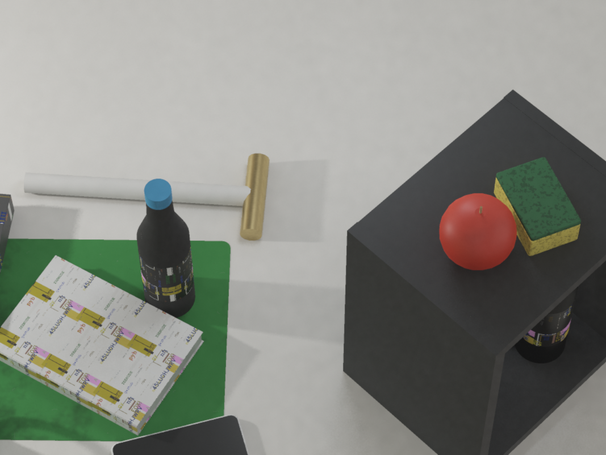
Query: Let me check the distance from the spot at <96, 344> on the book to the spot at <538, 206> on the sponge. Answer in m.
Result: about 0.58 m
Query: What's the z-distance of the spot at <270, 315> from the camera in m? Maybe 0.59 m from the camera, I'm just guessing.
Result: about 2.39 m
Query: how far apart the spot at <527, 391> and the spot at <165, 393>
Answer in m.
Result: about 0.42 m
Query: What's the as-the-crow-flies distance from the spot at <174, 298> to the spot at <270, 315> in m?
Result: about 0.12 m
